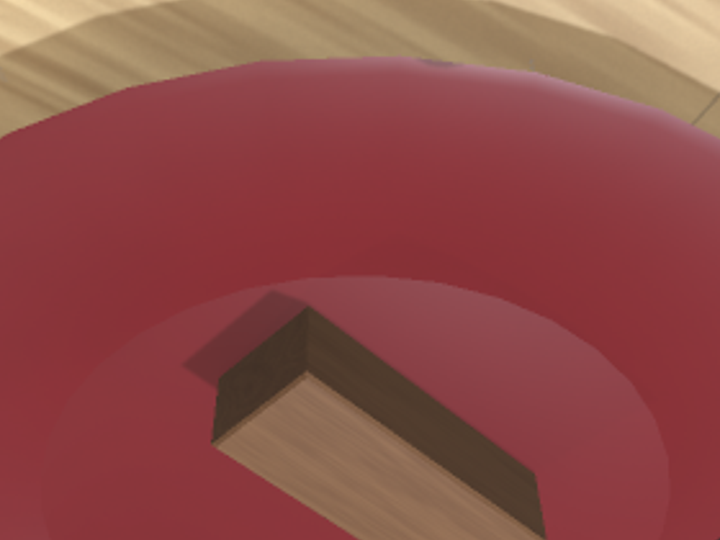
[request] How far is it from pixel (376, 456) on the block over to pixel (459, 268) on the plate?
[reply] About 3.7 cm.
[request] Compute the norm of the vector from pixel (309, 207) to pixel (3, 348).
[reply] About 6.4 cm.
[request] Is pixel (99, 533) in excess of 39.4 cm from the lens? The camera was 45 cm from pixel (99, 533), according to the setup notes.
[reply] Yes.
